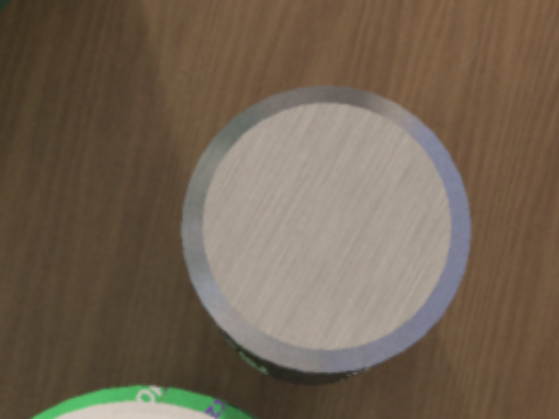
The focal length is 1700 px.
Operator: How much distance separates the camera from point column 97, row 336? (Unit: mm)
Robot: 439
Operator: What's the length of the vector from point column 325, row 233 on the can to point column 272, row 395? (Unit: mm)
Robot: 137
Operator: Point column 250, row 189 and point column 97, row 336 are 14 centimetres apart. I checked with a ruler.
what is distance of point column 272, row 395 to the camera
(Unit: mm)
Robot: 432
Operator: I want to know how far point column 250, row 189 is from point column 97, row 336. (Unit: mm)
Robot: 140
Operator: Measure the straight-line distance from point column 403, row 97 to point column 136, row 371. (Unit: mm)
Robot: 98
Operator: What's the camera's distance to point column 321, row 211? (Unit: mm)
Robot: 304
